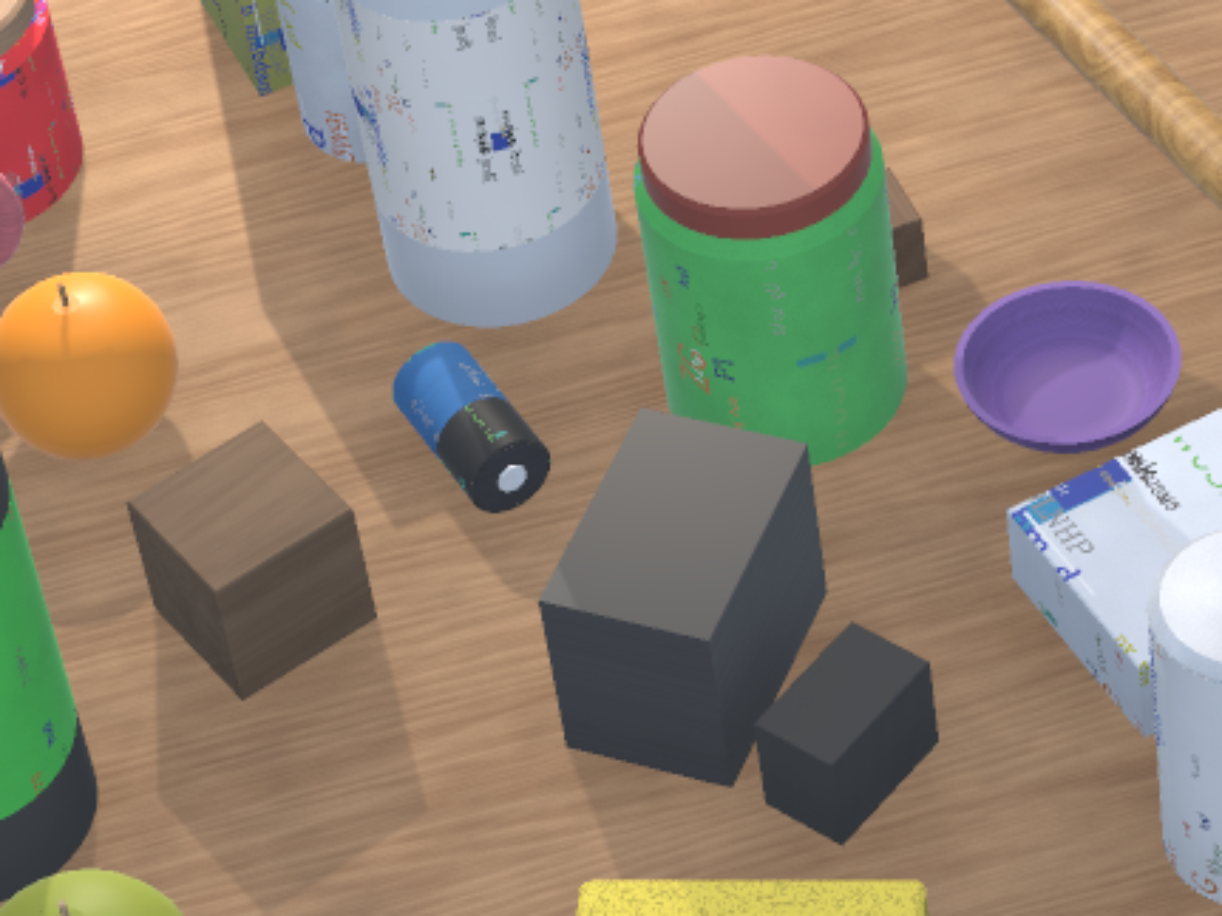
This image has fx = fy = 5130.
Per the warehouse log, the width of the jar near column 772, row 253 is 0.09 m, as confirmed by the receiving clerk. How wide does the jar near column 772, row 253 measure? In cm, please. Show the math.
Actual span = 9.0 cm, as given
No estimate is needed, so the answer is 9.0 cm.
